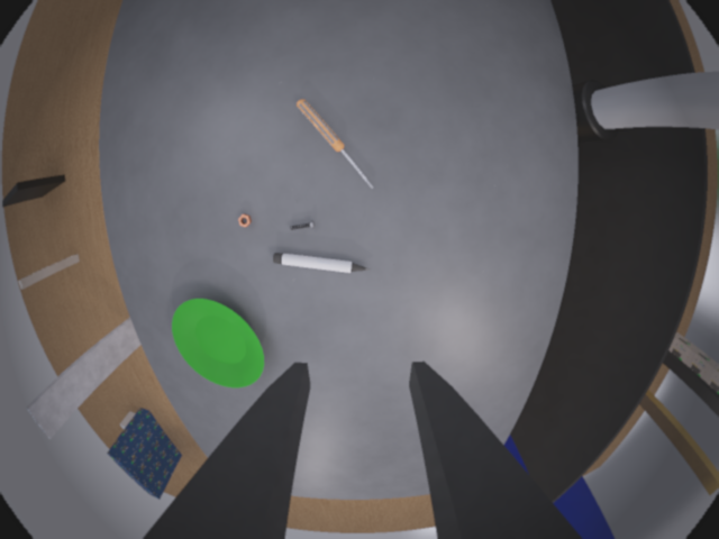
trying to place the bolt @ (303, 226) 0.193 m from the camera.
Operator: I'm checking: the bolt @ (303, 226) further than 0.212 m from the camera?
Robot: yep
